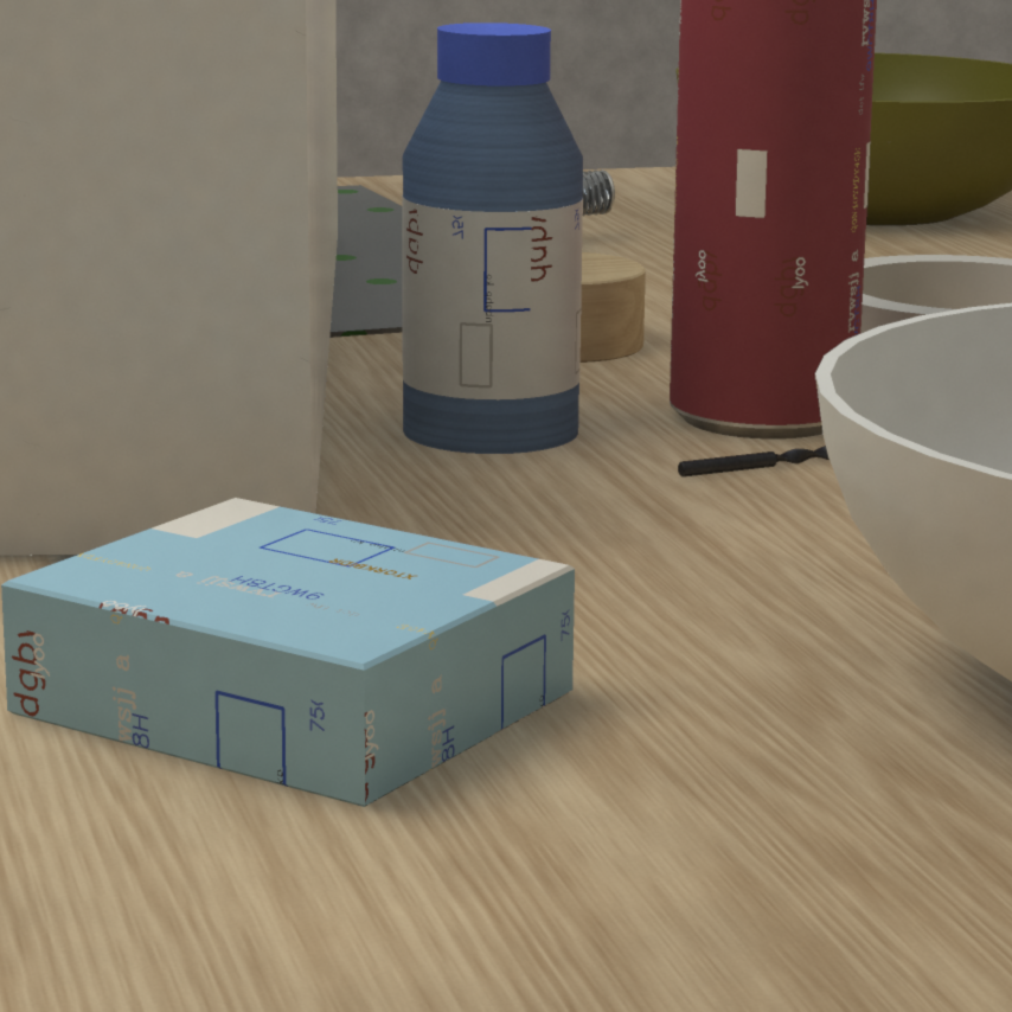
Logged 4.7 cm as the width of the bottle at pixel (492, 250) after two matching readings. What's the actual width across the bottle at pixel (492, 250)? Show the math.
Real size = 4.7 cm (as stated)
So the width is 4.7 cm.
